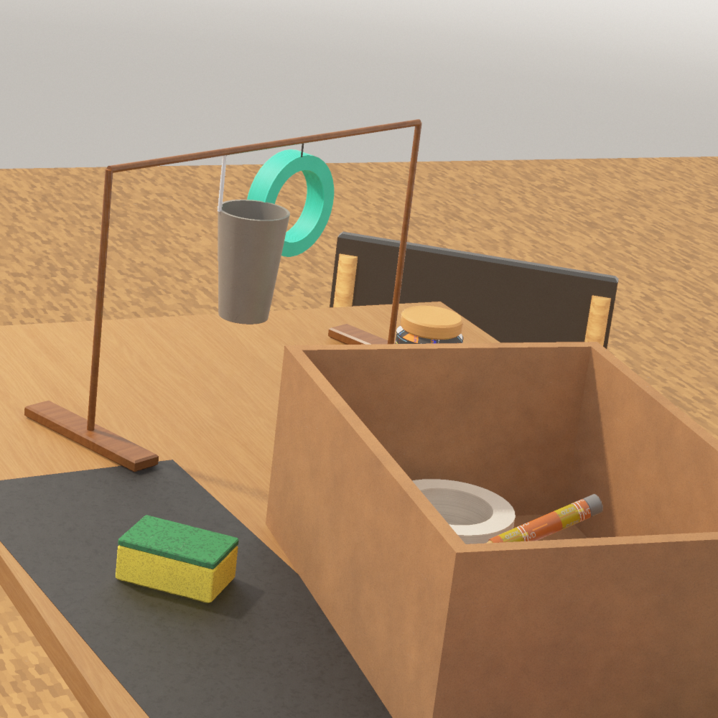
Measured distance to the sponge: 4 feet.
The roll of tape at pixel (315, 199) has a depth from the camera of 5 feet.
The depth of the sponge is 4 feet.
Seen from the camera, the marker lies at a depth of 4 feet.
